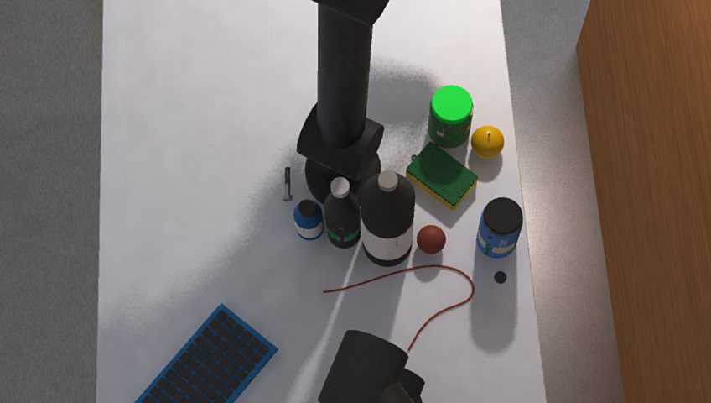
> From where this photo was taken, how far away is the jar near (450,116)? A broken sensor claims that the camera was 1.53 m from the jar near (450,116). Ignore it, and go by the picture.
2.11 m
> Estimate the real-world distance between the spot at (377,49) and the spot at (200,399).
0.73 m
